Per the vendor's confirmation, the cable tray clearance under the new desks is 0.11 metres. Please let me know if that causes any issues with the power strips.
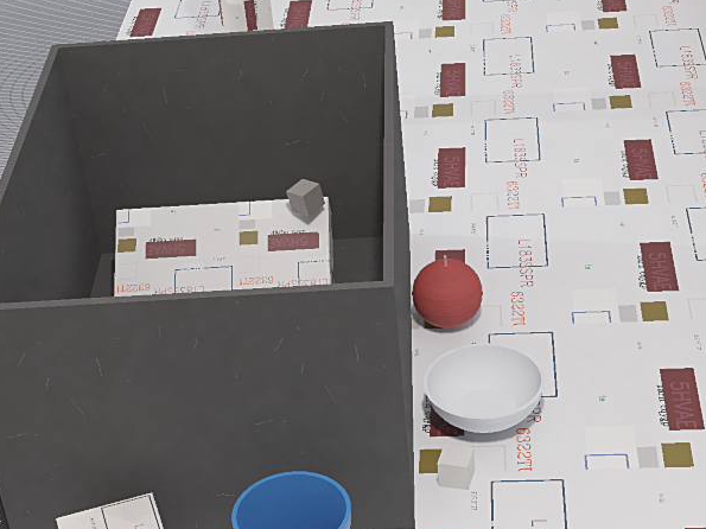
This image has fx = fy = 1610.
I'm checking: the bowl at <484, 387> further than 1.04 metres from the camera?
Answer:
yes
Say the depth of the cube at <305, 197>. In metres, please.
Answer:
1.385
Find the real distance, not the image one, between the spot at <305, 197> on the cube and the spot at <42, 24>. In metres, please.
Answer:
2.91
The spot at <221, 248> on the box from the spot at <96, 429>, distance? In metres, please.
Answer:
0.305
